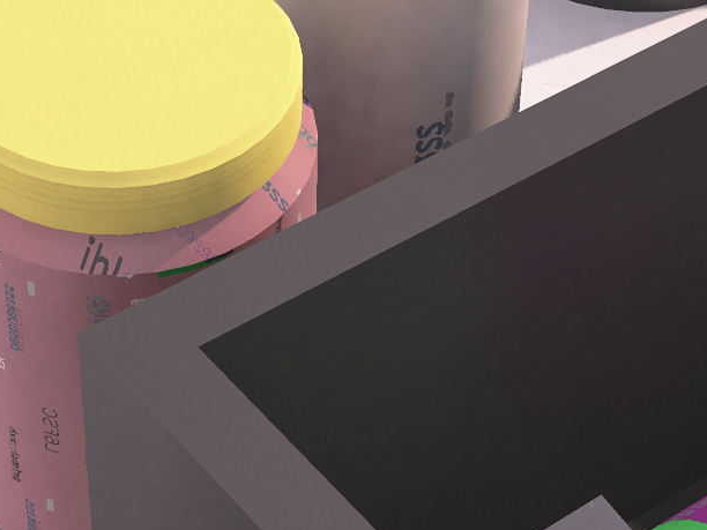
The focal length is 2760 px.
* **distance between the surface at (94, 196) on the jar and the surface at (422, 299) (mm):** 59
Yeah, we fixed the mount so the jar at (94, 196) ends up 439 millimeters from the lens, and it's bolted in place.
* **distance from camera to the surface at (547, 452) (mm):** 498
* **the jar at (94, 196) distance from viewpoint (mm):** 439
